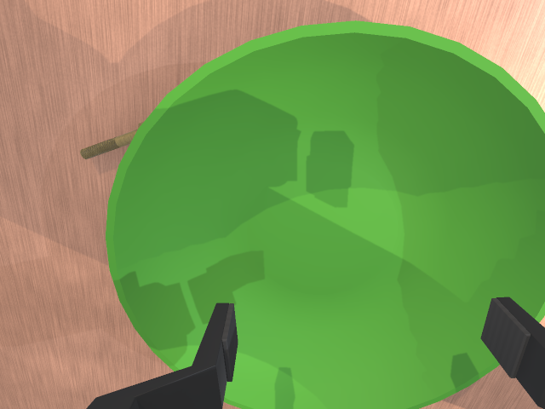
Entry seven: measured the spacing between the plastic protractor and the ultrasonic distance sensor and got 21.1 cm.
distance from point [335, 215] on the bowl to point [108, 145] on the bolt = 10.8 cm
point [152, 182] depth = 12.5 cm
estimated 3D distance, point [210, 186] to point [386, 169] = 7.9 cm
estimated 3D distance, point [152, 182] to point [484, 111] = 12.2 cm
